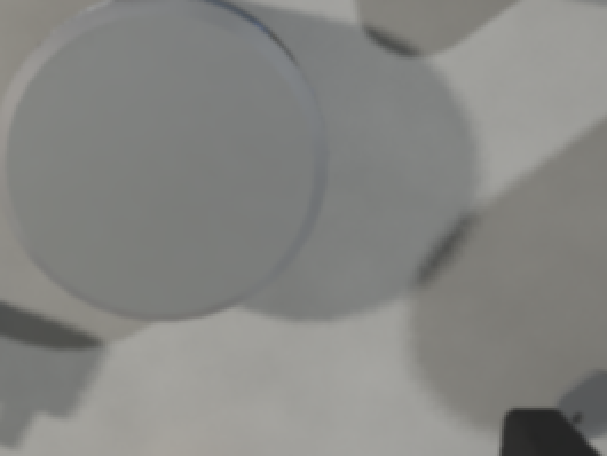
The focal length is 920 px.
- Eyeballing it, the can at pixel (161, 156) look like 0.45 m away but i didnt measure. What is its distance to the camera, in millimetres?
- about 225 mm
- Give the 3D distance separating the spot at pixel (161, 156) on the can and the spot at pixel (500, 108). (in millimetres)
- about 99 mm
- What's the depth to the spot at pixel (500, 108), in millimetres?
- about 266 mm
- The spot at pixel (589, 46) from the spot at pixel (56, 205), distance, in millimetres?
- about 150 mm
